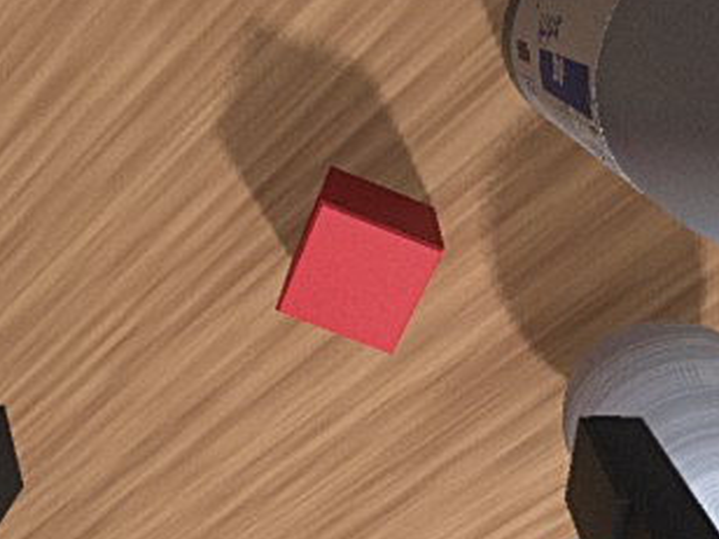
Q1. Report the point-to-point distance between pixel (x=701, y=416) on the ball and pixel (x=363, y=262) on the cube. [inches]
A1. Going straight from pixel (x=701, y=416) on the ball to pixel (x=363, y=262) on the cube covers 3.8 in.

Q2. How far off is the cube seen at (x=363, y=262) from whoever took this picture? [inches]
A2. Seen from the camera, the cube seen at (x=363, y=262) lies at a depth of 6.8 in.

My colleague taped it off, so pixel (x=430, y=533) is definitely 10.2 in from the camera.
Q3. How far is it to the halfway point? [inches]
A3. That would be 5.1 in.

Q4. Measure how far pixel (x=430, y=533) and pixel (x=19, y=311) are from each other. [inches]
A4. Between pixel (x=430, y=533) and pixel (x=19, y=311), the distance is 7 in.

